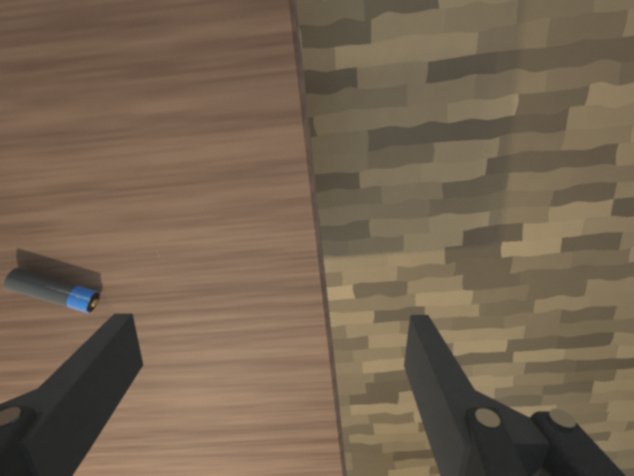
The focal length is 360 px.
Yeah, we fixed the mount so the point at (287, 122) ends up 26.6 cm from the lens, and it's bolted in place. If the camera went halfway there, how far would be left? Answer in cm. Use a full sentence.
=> That would be 13.3 cm.
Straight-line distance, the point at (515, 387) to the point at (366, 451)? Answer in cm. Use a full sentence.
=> The 3D distance between the point at (515, 387) and the point at (366, 451) comes to 69.8 cm.
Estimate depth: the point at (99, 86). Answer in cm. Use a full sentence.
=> The point at (99, 86) has a depth from the camera of 26 cm.
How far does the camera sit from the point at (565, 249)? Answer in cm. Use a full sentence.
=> The camera sees the point at (565, 249) at a depth of 121.9 cm.
